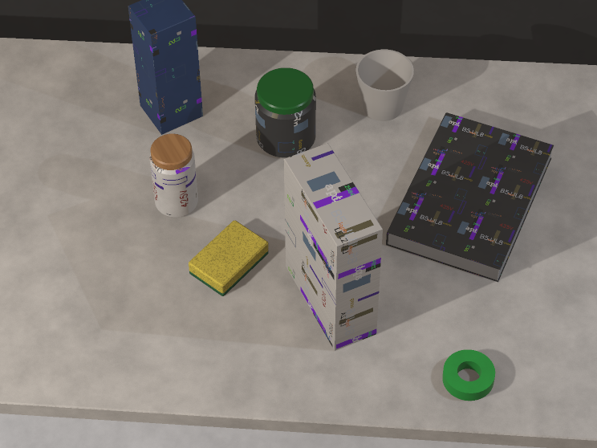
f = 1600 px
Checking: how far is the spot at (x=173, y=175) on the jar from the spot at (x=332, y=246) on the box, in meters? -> 0.33 metres
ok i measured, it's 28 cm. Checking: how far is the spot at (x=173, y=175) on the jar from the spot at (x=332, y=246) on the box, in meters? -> 0.28 metres
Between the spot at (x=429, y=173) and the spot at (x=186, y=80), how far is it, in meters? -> 0.32 metres
